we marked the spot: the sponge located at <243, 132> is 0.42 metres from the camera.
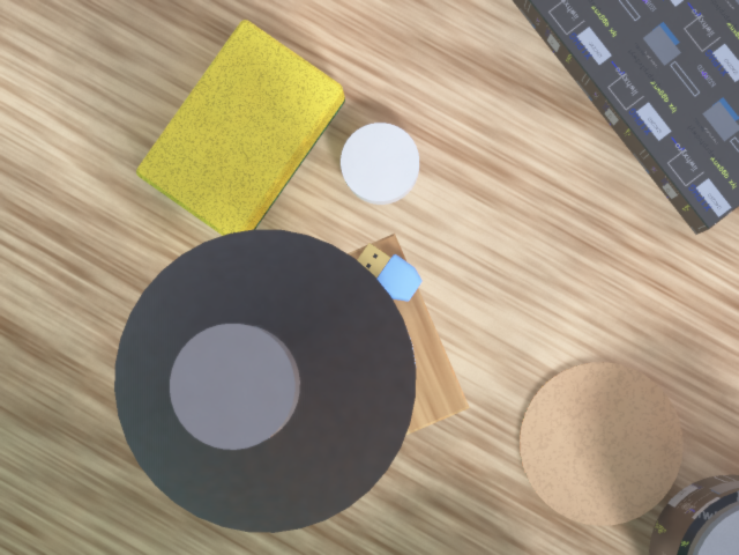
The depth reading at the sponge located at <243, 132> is 0.42 metres.
